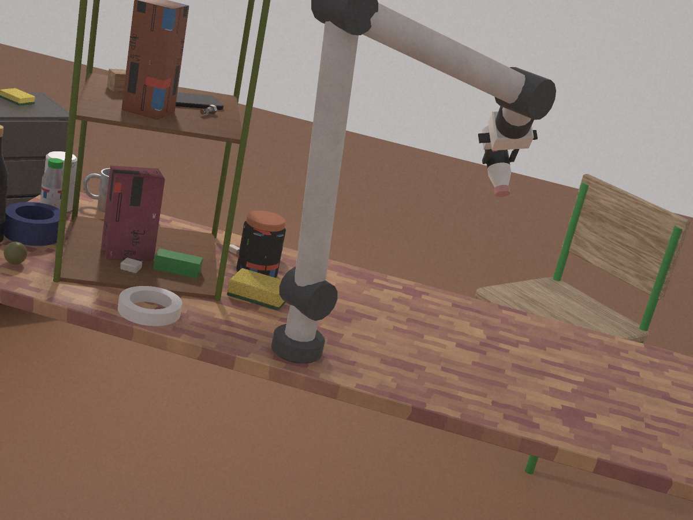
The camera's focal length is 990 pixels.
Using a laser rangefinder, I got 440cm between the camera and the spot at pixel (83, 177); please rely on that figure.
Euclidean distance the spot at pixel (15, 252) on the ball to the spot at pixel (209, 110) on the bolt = 41cm
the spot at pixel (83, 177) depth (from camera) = 440cm
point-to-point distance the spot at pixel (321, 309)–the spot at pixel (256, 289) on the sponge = 22cm
